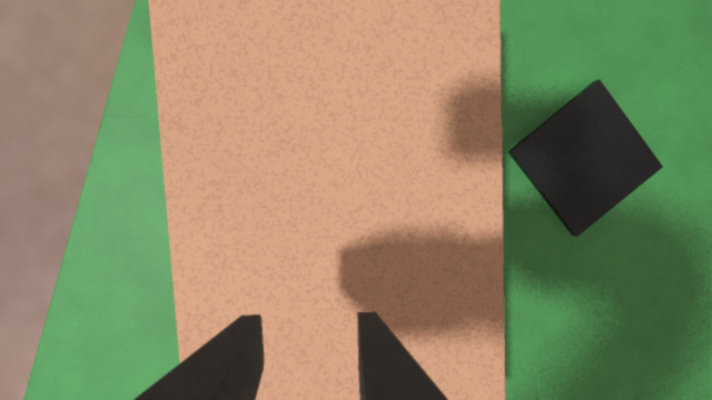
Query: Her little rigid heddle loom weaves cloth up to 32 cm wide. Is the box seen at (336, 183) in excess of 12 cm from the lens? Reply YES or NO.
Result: YES.
